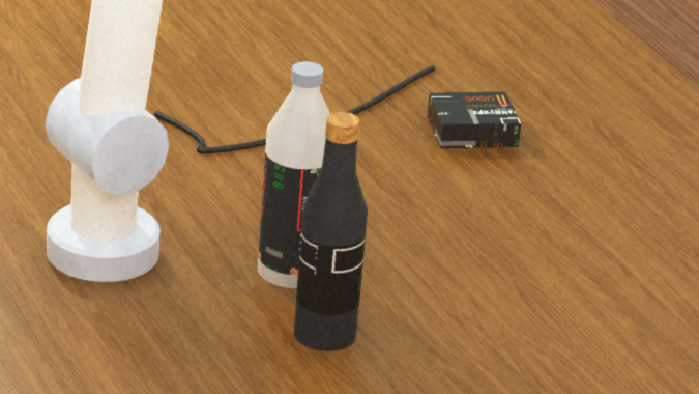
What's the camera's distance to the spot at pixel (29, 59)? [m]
2.91
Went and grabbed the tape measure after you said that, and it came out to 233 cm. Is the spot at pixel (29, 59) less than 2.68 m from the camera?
yes
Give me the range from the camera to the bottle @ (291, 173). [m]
1.97
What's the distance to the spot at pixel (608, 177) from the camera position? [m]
2.22
